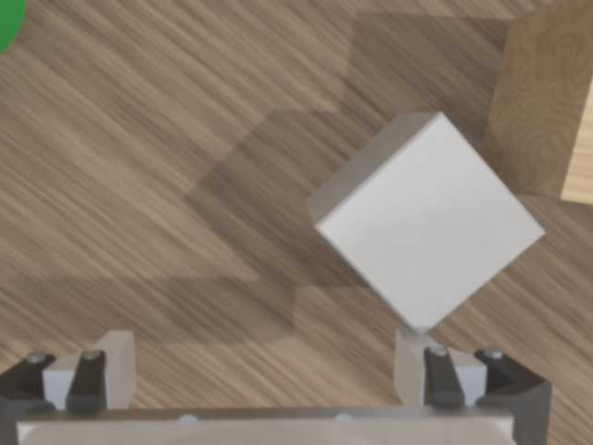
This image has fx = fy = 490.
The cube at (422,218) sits 14.5 cm from the camera.
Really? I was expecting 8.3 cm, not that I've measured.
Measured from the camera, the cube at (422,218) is 14.5 cm away.
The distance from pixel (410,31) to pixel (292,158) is 6.2 cm.
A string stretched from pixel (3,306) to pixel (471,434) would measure 17.9 cm.
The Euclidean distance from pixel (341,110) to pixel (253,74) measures 3.5 cm.
